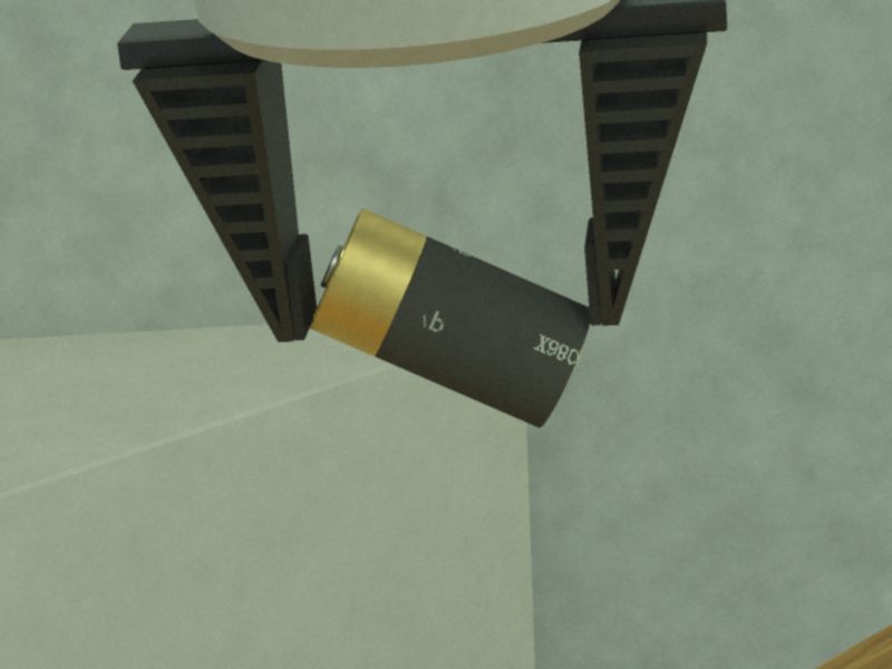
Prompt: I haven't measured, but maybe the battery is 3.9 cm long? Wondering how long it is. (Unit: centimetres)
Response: 5.2

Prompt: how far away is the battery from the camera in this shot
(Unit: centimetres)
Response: 49.5

